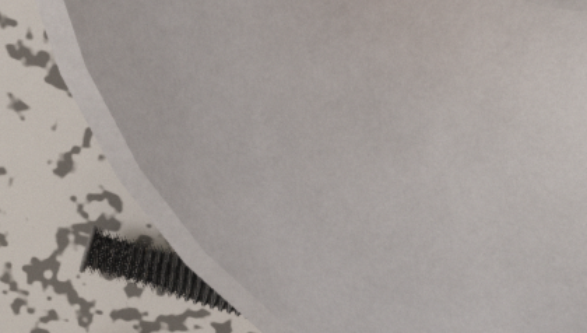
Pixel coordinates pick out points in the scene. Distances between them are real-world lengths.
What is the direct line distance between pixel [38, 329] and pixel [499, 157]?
approximately 10.5 cm

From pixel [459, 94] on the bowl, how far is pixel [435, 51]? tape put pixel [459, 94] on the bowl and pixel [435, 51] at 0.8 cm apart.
0.8 cm

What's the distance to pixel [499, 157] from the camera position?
approximately 12.5 cm

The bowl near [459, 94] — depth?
approximately 12.4 cm

